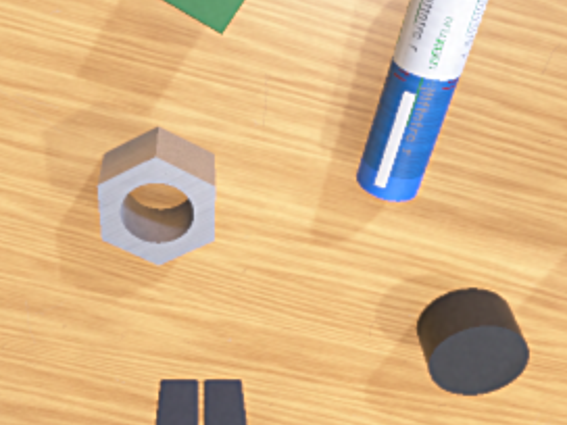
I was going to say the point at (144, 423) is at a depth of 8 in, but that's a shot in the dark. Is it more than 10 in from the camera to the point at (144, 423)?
yep
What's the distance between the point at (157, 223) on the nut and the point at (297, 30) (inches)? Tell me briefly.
Close to 3 in.
